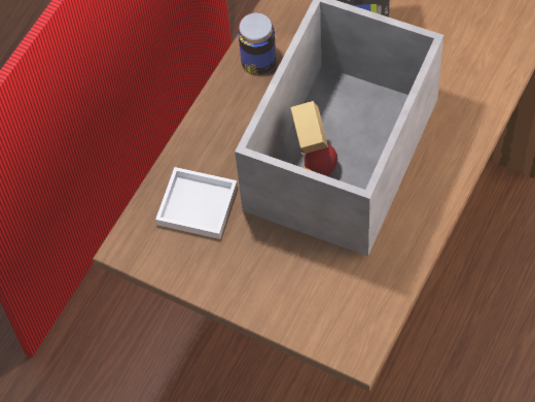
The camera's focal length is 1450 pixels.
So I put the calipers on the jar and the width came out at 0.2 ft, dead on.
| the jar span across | 0.2 ft |
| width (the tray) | 0.4 ft |
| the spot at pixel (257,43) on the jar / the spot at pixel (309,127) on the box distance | 0.7 ft |
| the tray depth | 8.1 ft |
